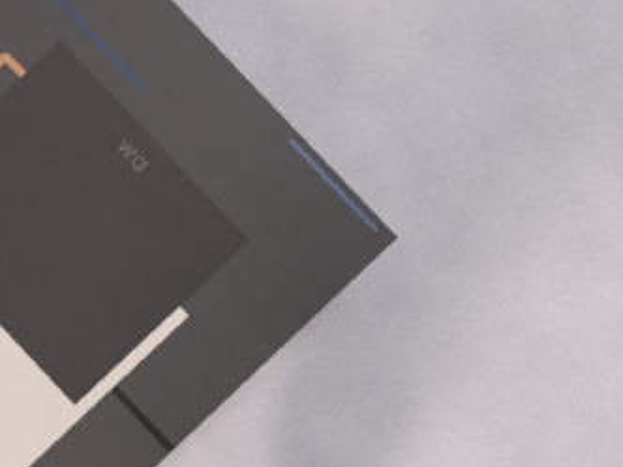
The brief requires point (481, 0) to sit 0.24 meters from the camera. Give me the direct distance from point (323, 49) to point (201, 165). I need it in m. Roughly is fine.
Looks like 0.04 meters.
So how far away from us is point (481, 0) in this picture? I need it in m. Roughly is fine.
Maybe 0.17 meters.
